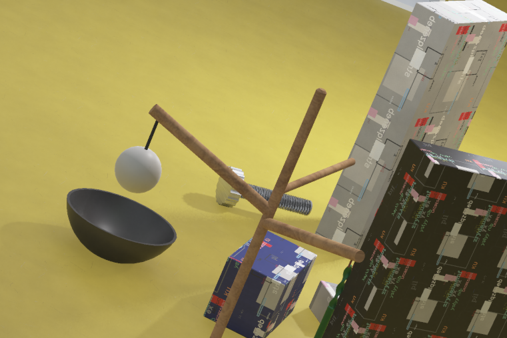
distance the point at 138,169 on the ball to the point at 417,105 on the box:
70 centimeters
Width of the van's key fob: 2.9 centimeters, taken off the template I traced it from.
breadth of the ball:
4 centimeters
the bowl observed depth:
250 centimeters
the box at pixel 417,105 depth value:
268 centimeters
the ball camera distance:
206 centimeters
